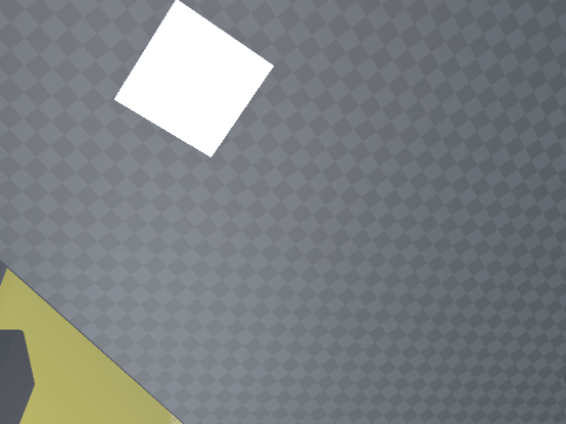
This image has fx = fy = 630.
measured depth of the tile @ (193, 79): 332 millimeters
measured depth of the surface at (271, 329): 414 millimeters
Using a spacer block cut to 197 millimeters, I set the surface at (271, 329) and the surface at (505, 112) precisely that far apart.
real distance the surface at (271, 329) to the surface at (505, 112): 197 millimeters
